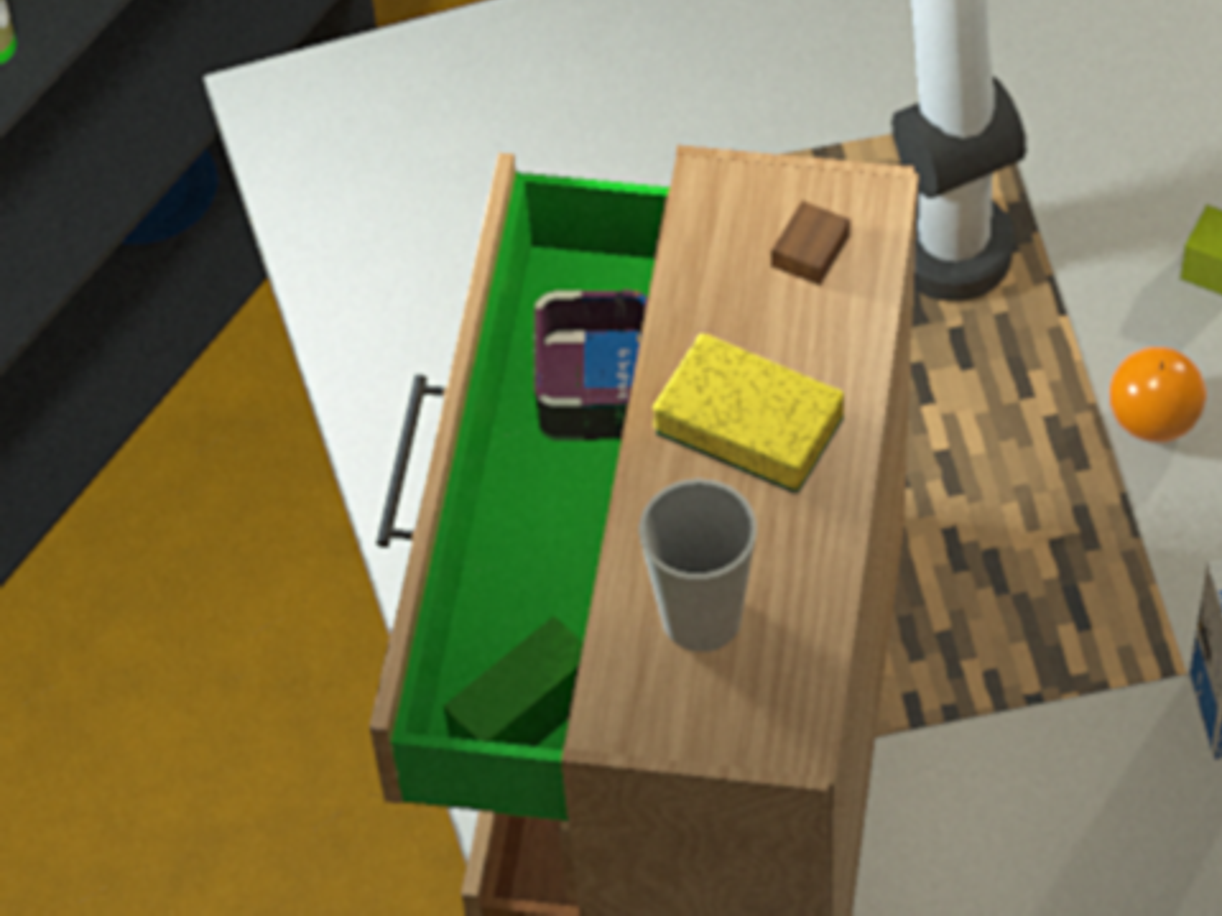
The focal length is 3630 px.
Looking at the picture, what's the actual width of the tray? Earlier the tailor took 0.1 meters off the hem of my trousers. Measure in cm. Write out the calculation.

Depth ≈ 270.0 cm
Edges: (534, 366), (633, 366)
Size in the image = 633 - 534 = 99 px
Physical size = depth · size in the image / focal length = 270.0 · 99 / 3630 = 7.4 cm
